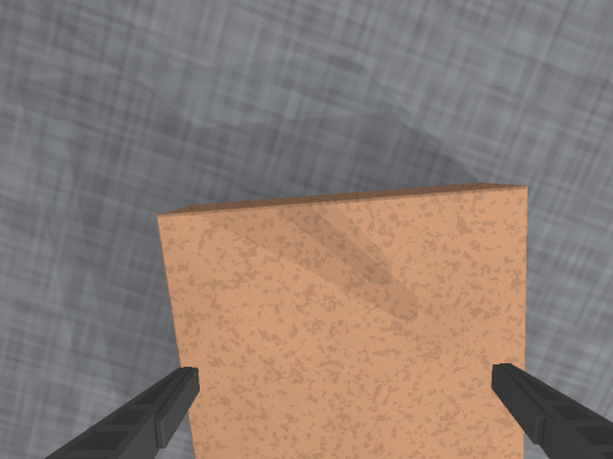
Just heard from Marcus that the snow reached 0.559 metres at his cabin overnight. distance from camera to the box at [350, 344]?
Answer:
0.129 metres.
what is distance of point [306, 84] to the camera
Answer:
0.153 metres.
